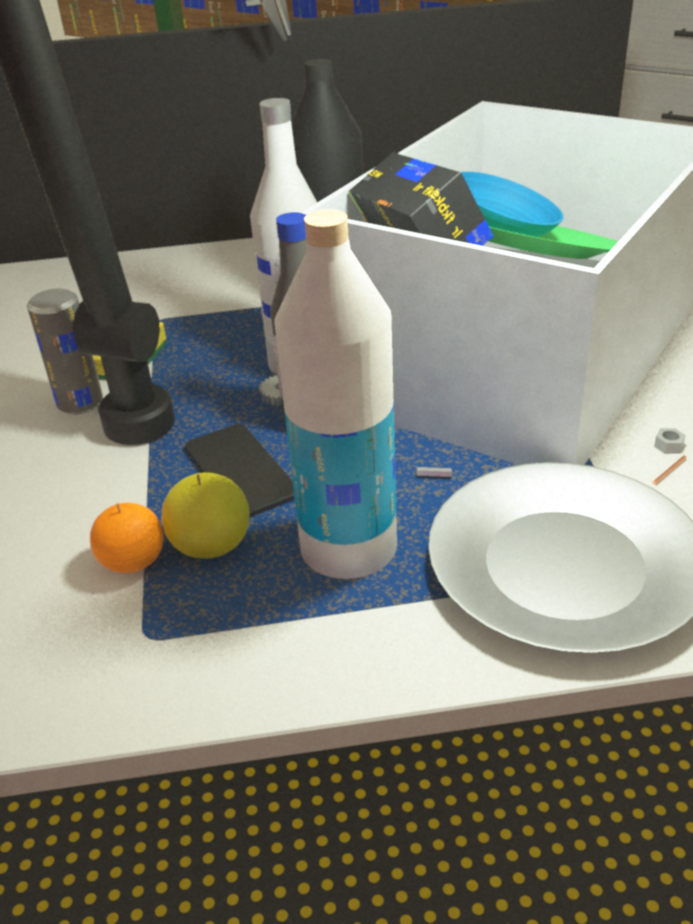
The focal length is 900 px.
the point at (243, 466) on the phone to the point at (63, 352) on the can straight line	23.9 centimetres
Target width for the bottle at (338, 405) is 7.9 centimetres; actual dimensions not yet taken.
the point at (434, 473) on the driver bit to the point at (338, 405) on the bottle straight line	23.6 centimetres
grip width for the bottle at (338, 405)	8.5 centimetres
